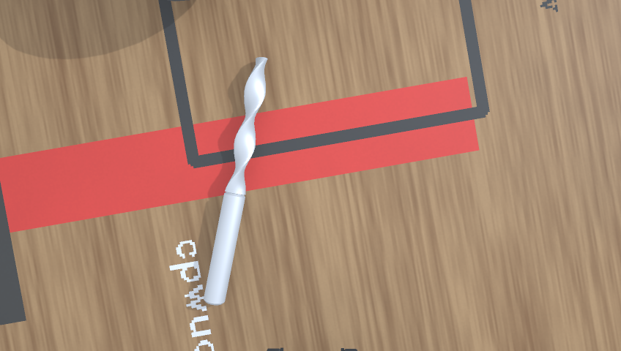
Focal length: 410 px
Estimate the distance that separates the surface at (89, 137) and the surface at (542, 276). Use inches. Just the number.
6
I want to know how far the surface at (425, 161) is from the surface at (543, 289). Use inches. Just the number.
2
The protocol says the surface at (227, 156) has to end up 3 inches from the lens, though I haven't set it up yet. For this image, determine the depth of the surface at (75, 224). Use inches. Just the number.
5
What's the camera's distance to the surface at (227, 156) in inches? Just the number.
5
